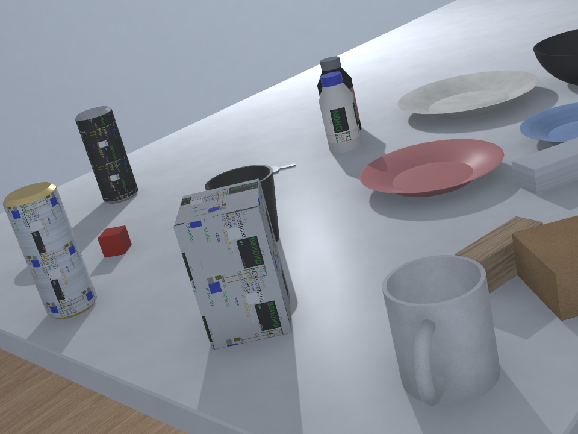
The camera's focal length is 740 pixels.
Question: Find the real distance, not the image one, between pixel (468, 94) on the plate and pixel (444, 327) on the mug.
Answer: ~76 cm

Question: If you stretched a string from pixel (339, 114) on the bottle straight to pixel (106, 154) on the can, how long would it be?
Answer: ~33.2 cm

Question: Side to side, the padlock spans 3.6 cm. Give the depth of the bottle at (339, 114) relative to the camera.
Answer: ~103.2 cm

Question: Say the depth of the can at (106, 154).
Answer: ~105.1 cm

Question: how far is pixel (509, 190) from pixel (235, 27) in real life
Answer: ~329 cm

